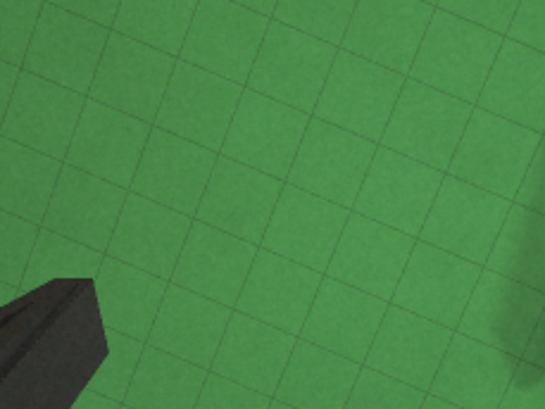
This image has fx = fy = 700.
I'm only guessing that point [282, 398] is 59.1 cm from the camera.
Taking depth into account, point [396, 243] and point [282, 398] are 5.6 cm apart.
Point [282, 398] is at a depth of 20.7 cm.
